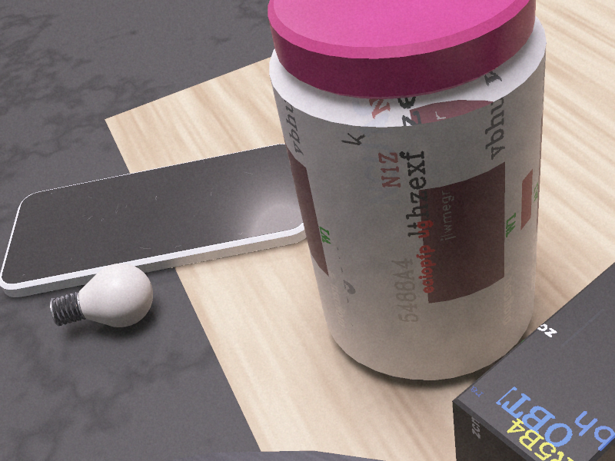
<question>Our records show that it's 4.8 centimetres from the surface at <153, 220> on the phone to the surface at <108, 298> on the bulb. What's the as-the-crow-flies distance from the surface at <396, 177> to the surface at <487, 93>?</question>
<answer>2.5 centimetres</answer>
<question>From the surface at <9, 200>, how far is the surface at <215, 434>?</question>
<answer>15.3 centimetres</answer>
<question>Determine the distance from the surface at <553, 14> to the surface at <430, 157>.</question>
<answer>22.5 centimetres</answer>
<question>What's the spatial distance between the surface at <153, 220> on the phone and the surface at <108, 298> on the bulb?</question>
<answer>4.8 centimetres</answer>
